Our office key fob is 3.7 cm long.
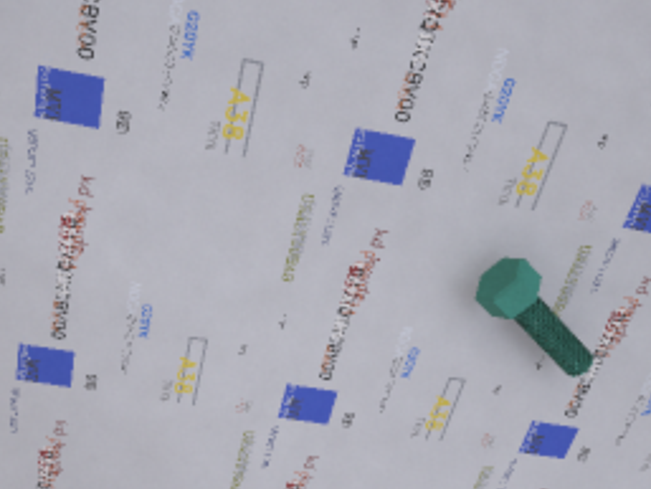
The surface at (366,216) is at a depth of 15 cm.
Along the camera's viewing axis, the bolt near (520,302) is 15 cm out.
